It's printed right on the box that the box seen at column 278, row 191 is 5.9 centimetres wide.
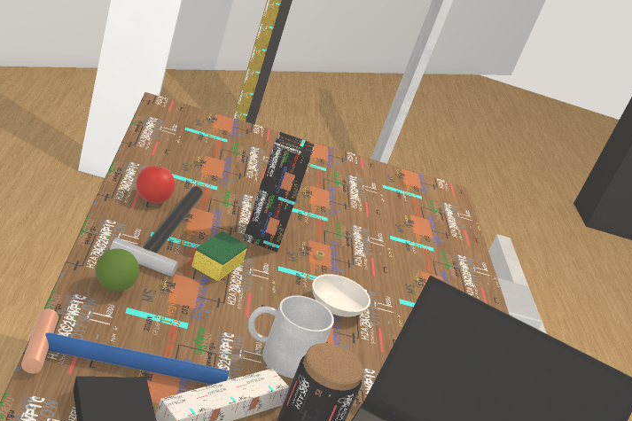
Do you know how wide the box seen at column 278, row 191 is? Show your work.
True size = 5.9 cm (given)
No estimate is needed, so the answer is 5.9 cm.
